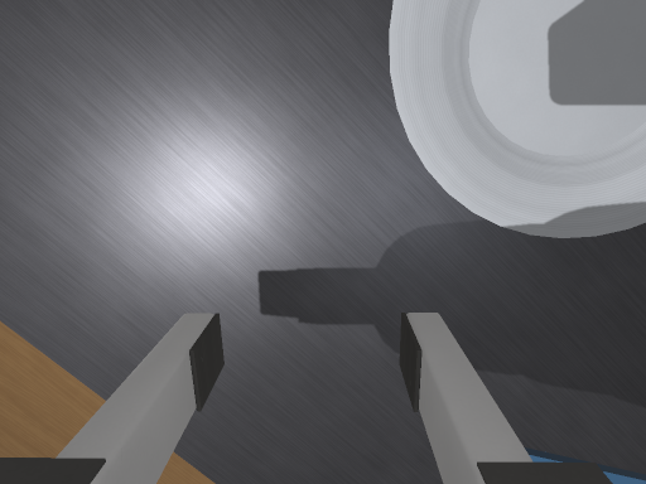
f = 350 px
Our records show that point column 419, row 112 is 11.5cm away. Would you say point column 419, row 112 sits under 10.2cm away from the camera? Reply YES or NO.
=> NO
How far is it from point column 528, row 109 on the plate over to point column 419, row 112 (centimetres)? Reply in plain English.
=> From point column 528, row 109 on the plate to point column 419, row 112 it is 3.9cm.
